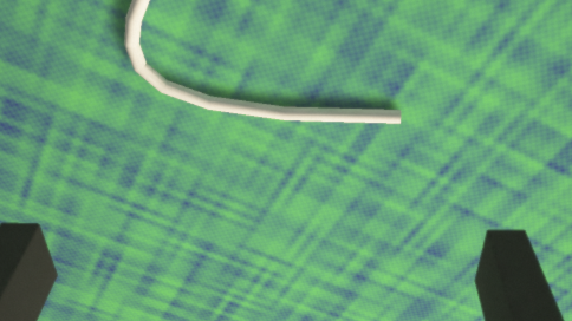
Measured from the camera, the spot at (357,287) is 27 cm away.
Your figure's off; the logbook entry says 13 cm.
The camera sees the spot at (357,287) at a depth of 13 cm.
